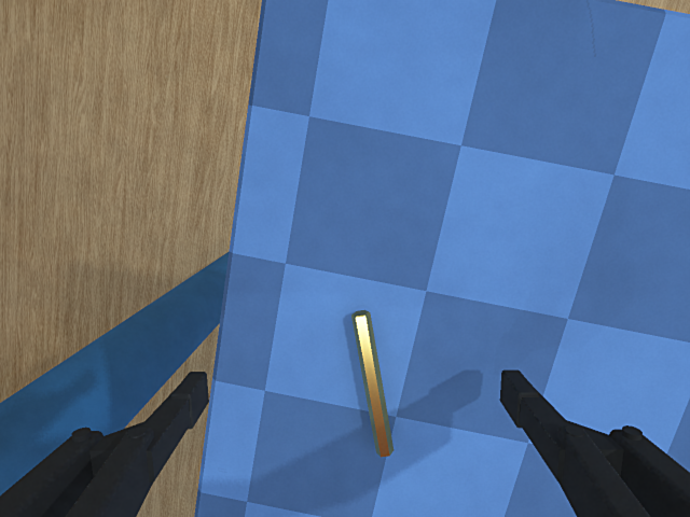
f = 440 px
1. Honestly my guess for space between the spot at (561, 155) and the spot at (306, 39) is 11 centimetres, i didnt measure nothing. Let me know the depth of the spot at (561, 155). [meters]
0.153
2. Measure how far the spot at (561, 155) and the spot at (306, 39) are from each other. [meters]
0.095
